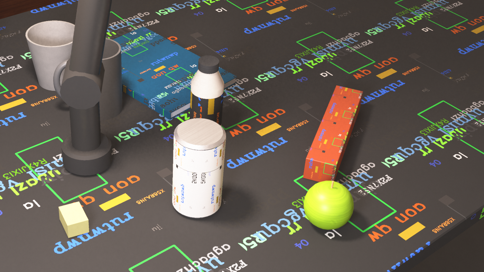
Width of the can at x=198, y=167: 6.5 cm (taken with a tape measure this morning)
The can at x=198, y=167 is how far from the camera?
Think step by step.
Actual size ≈ 6.5 cm (as stated)
Edge pixels: (173, 167), (223, 169)
Size in the image = sqrt((223 - 173)^2 + (169 - 167)^2) = 50 px
Focal length ≈ 780 px
Distance = focal length * actual size / size in the image = 780 * 6.5 / 50 = 101.4 cm
